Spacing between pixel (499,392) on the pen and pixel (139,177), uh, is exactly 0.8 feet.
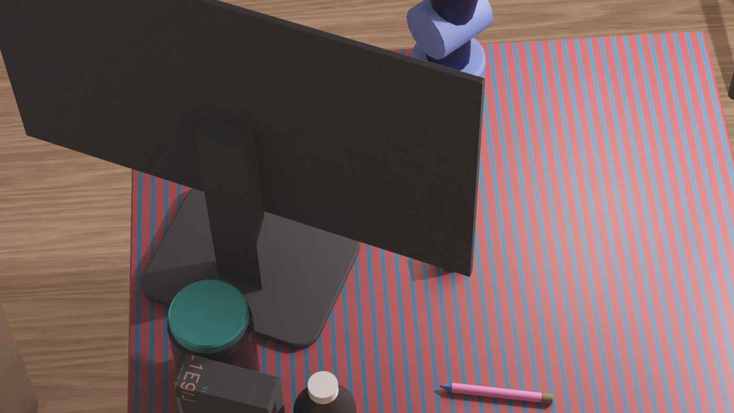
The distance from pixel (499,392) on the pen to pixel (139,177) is 0.8 feet.
